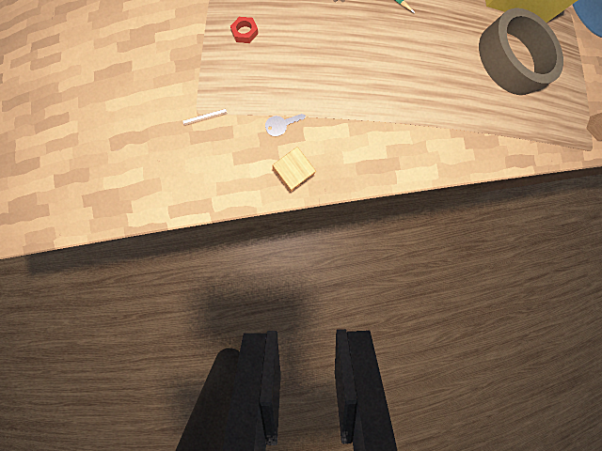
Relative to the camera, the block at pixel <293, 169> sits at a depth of 342 millimeters.
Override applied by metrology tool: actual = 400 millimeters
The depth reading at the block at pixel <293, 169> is 400 millimeters.
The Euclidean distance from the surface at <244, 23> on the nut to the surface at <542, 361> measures 1680 millimeters.
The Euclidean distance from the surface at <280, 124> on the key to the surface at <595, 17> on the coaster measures 627 millimeters.
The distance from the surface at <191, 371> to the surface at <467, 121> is 1199 millimeters.
